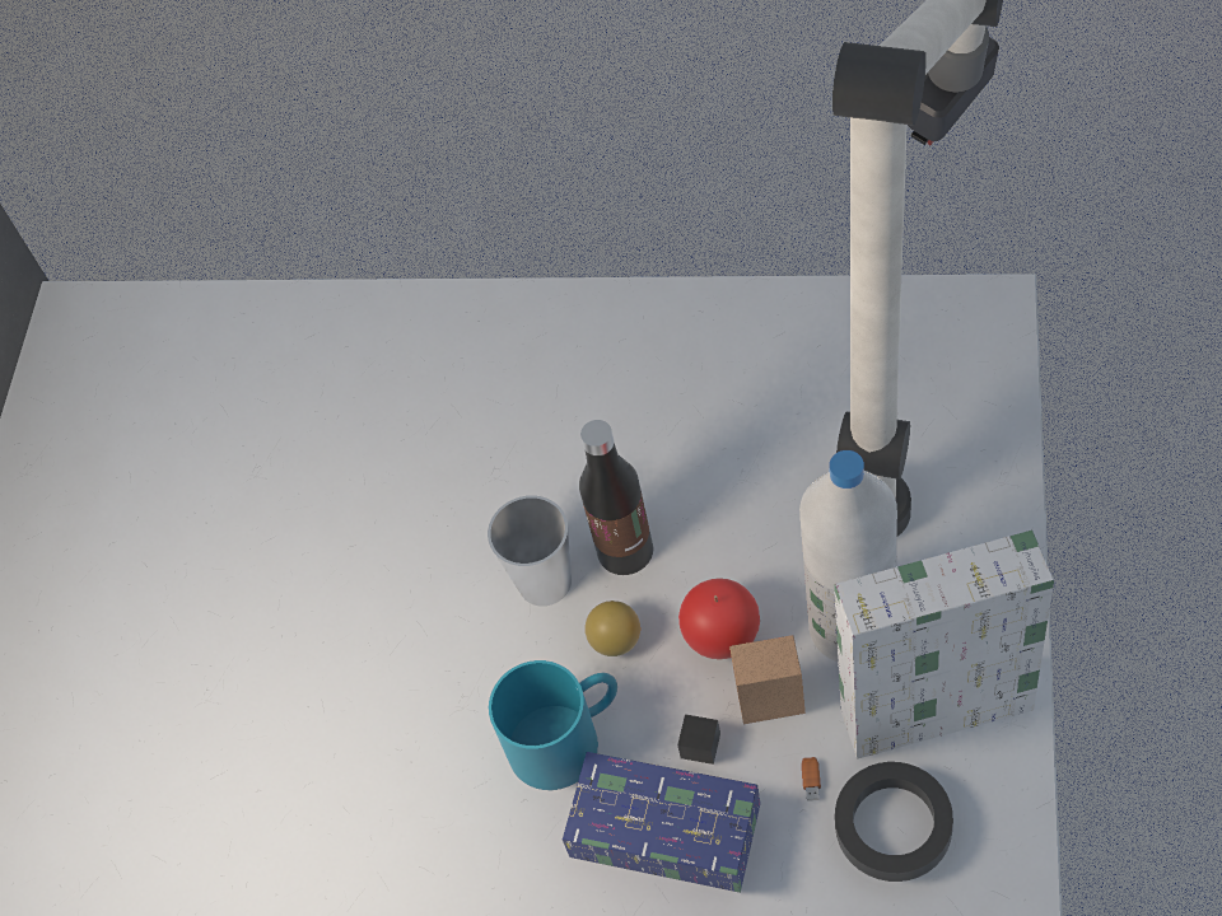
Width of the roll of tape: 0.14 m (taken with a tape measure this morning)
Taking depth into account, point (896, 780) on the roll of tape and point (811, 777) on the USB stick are 0.11 m apart.
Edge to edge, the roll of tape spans 0.14 m.
